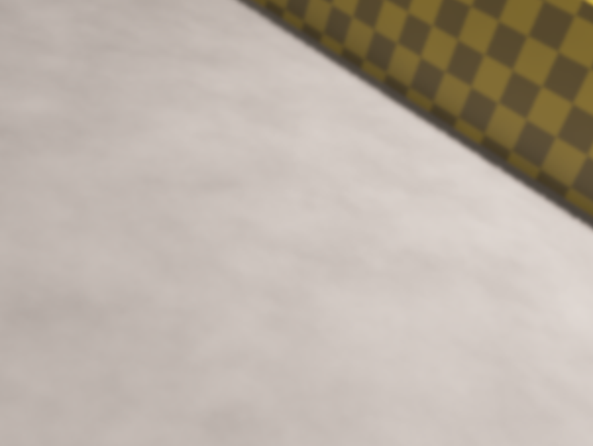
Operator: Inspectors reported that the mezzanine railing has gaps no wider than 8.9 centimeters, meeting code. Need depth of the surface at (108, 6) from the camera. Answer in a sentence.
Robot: The distance between the lens and the surface at (108, 6) is 79 centimeters.
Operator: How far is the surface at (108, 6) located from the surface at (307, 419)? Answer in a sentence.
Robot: The Euclidean distance from the surface at (108, 6) to the surface at (307, 419) measures 54.7 centimeters.
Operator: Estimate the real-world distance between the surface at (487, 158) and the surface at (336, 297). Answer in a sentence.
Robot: In the real scene, the surface at (487, 158) and the surface at (336, 297) are separated by 31.3 centimeters, point to point.
